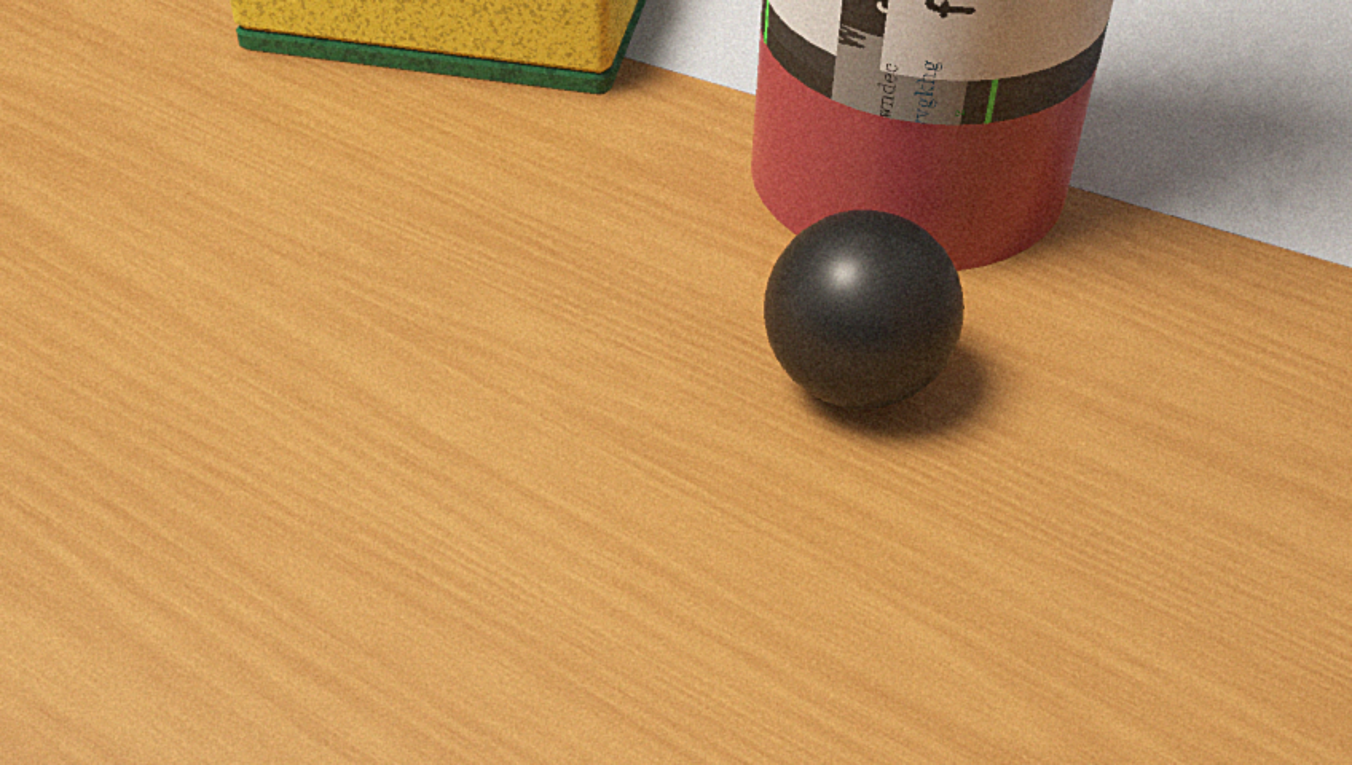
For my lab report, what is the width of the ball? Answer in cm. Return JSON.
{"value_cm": 3.9}
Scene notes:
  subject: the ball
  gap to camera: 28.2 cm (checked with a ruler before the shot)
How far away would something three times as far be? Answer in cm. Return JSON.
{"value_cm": 84.6}
